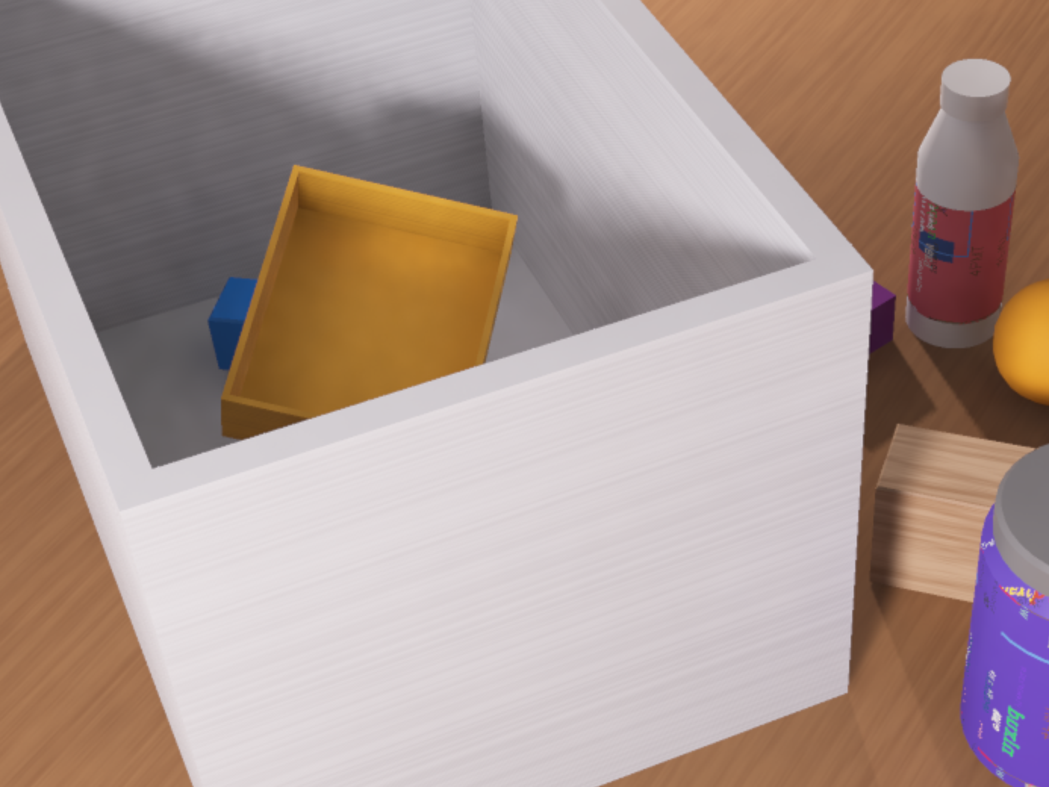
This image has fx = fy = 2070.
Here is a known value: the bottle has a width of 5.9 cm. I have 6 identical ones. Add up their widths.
35.4 cm
